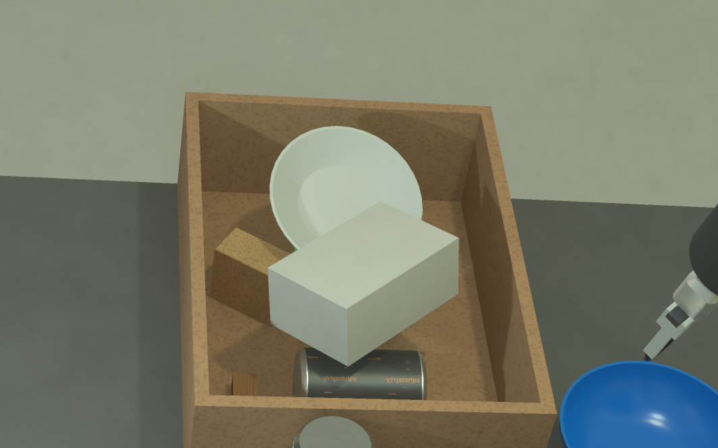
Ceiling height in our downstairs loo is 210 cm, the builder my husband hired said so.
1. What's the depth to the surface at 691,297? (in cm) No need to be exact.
129 cm.
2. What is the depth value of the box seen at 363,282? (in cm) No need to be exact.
159 cm.
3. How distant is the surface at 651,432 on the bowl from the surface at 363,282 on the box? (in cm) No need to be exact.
32 cm.
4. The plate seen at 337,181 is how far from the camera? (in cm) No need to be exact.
177 cm.
